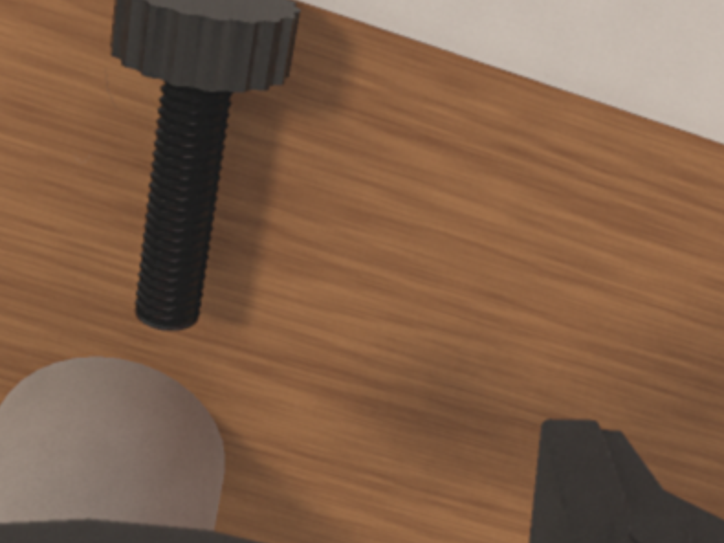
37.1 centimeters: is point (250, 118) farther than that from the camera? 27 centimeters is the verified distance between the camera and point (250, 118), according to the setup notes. No.
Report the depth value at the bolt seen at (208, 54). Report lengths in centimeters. Approximately 22.1 centimeters.
